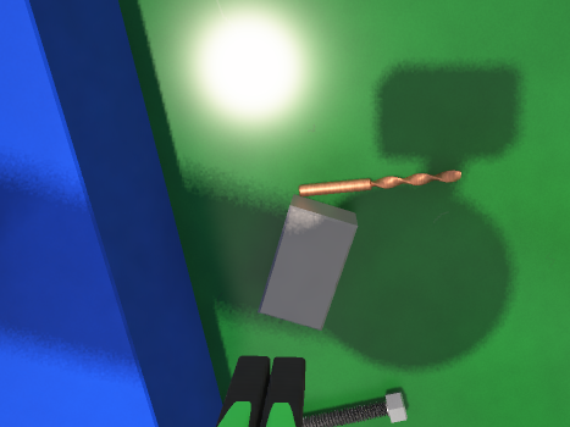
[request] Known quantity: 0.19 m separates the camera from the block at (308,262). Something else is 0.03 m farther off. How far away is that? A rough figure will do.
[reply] 0.22 m
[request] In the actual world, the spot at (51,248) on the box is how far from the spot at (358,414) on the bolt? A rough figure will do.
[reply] Approximately 0.15 m
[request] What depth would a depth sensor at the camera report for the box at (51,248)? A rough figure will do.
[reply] Approximately 0.15 m
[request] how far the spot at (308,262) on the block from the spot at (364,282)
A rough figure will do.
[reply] Approximately 0.04 m
